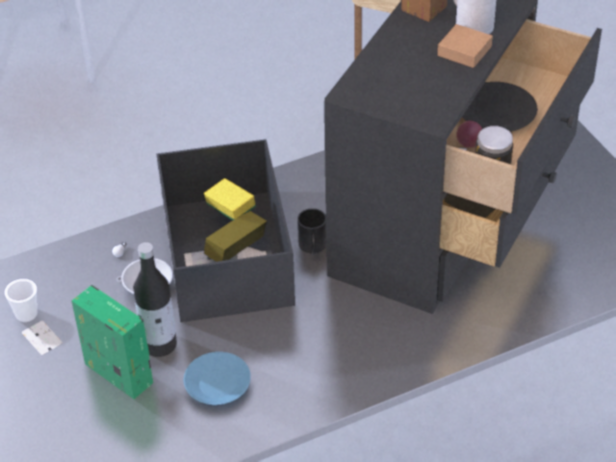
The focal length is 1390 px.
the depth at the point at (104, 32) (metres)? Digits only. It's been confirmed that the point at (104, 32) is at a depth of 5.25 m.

5.25

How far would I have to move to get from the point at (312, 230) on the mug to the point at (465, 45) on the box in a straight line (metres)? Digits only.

0.58

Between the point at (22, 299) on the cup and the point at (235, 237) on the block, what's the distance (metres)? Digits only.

0.5

